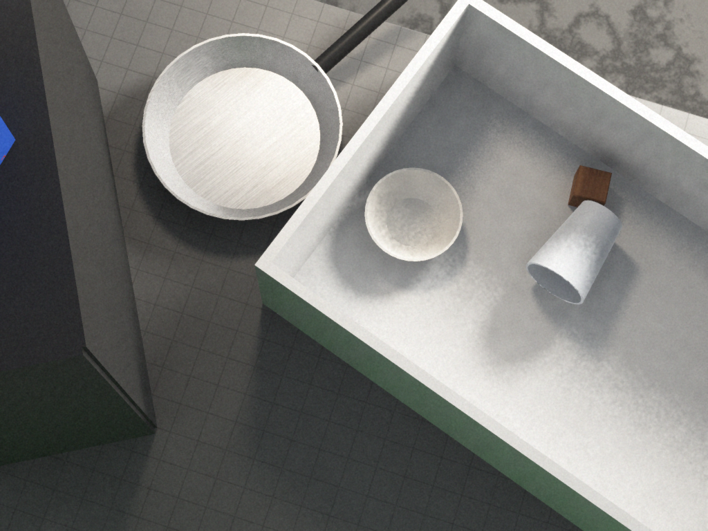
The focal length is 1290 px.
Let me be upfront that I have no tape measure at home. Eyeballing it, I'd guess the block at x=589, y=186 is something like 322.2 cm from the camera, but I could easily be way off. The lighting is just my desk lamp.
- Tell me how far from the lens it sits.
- Around 153.6 cm.
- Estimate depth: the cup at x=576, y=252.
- Maybe 147.7 cm.
